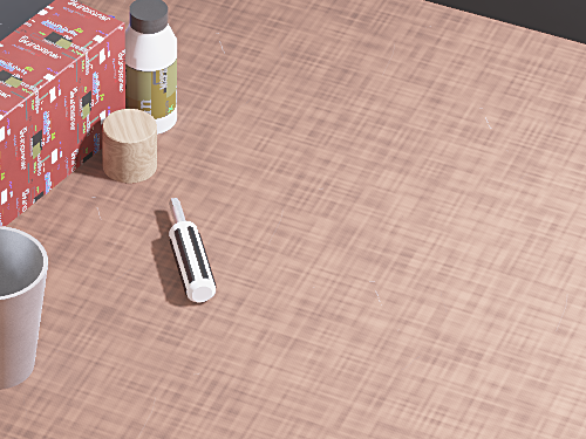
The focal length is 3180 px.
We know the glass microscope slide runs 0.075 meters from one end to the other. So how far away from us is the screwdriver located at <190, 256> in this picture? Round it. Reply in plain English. The screwdriver located at <190, 256> sits about 2.4 meters away.
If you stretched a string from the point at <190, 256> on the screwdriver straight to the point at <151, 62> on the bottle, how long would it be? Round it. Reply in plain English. I'd say 0.2 meters.
